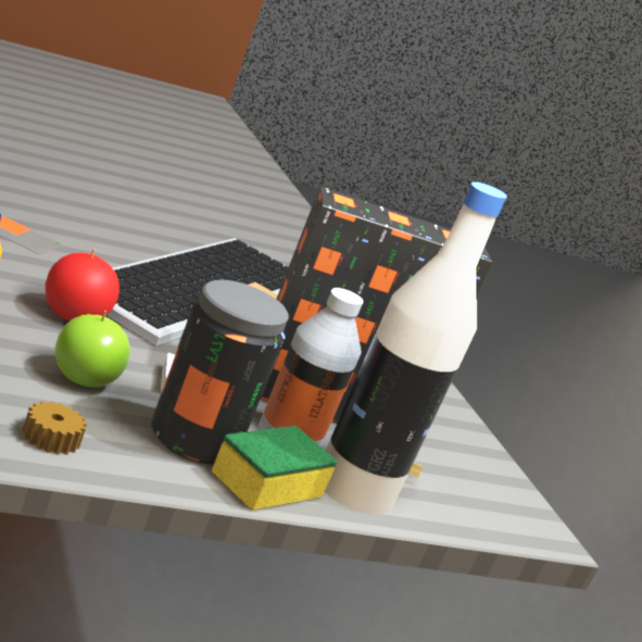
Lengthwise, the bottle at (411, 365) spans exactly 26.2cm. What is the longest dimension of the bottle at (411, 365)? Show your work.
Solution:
True span ≈ 26.2 cm, as given
So the length is 26.2 cm.
